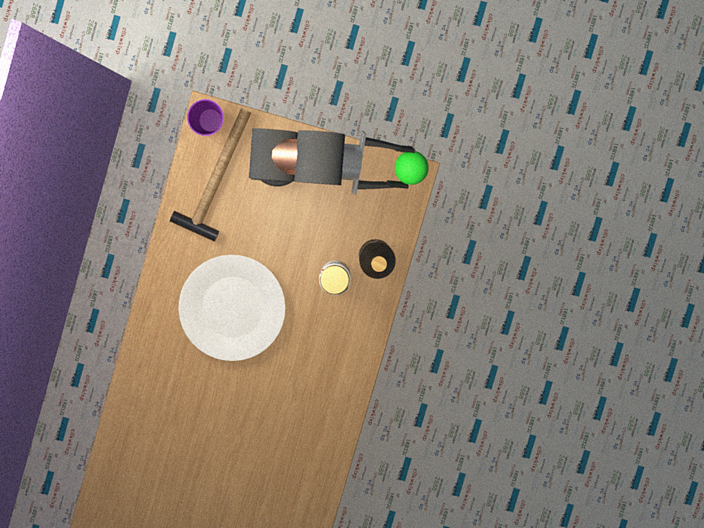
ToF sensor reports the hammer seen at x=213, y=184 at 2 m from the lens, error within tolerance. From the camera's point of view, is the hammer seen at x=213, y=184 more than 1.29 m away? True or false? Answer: true
